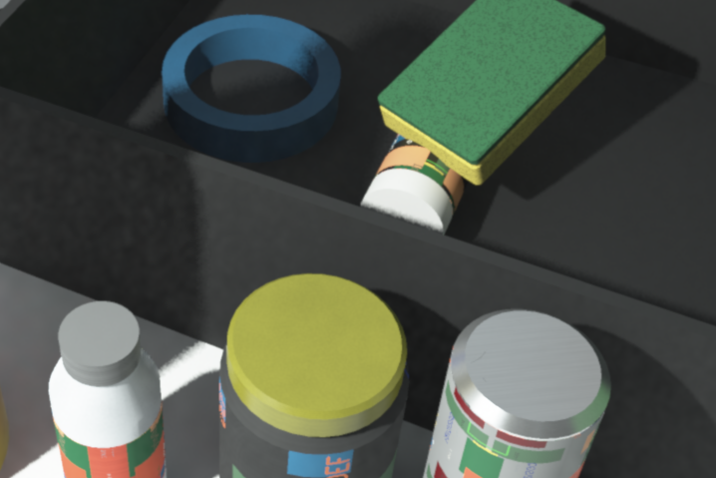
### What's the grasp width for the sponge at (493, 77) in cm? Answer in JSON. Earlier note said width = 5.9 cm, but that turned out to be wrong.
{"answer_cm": 6.8}

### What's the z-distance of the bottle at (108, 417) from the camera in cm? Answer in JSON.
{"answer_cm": 44.9}

